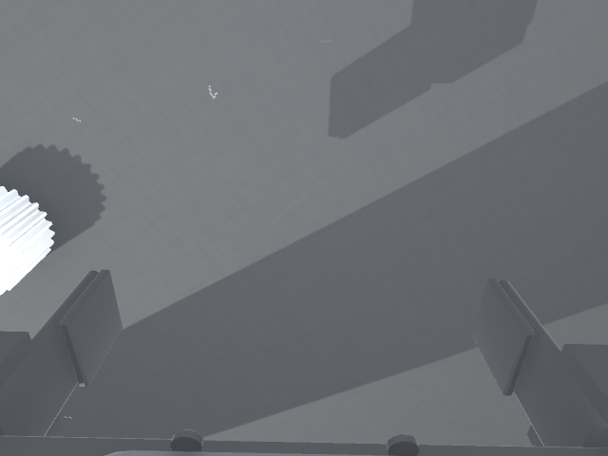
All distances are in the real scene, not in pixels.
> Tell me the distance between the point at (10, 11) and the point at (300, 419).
211 millimetres.
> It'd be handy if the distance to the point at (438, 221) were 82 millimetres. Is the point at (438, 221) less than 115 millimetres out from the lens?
No.
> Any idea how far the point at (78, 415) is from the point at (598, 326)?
260 millimetres.
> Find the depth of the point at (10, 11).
129 millimetres.
